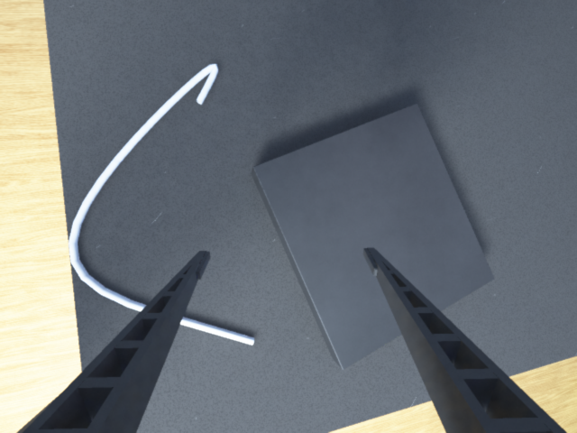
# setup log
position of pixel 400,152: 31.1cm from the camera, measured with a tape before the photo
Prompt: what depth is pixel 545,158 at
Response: It's 38.8cm away.

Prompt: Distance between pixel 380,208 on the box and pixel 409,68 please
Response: 19.3cm

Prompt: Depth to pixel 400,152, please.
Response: 31.1cm, going by the figure you gave.

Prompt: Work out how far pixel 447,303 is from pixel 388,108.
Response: I get 23cm.

